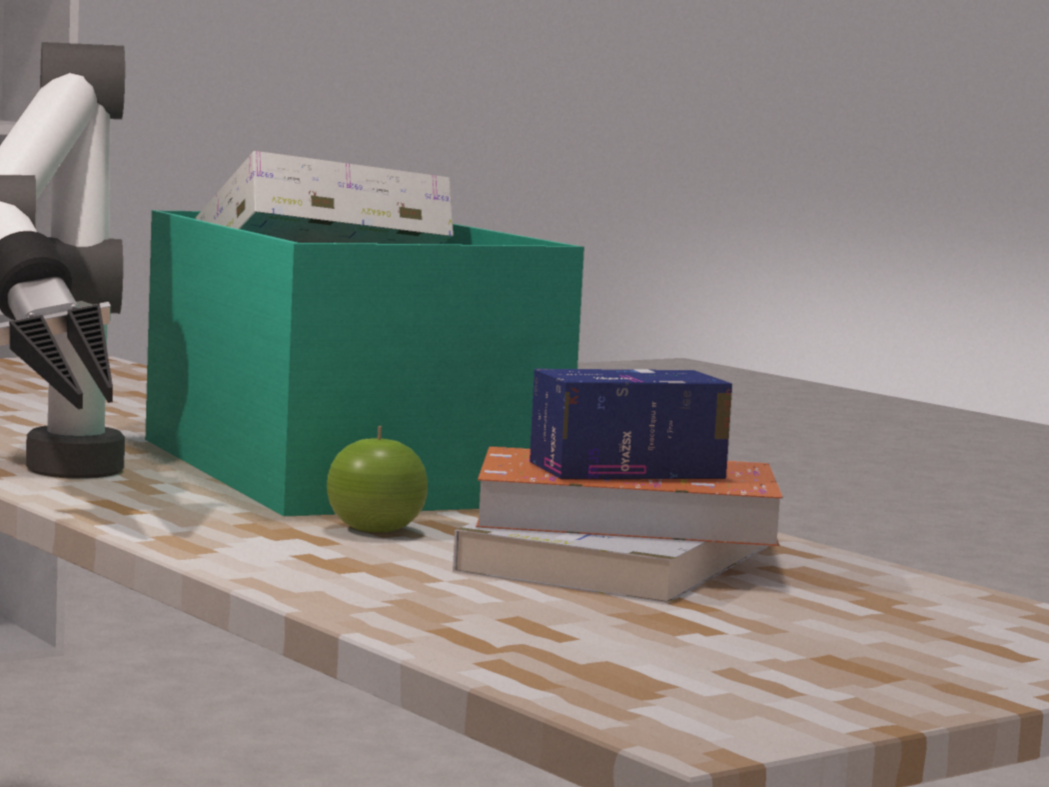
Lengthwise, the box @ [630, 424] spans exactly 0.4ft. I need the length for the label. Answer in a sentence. I'll go with the given 0.4ft.
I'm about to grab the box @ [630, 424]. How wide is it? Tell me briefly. 0.2ft wide.
